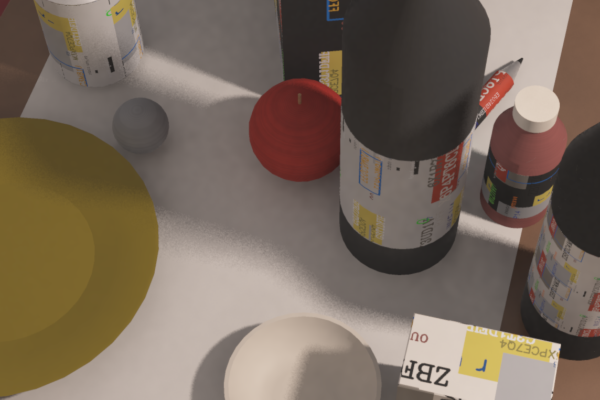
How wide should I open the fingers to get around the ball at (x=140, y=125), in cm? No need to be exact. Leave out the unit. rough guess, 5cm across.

4

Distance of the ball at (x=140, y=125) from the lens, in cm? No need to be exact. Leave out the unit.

97

